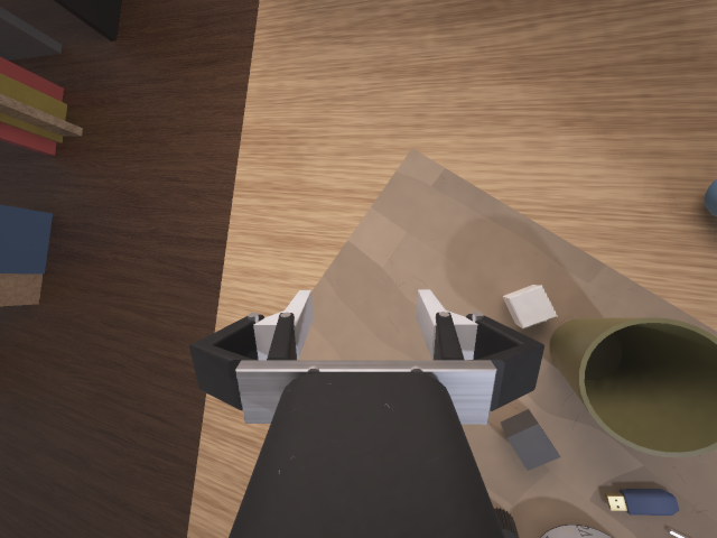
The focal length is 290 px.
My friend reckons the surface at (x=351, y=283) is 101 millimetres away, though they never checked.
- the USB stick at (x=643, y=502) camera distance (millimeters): 240
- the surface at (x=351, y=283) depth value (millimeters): 331
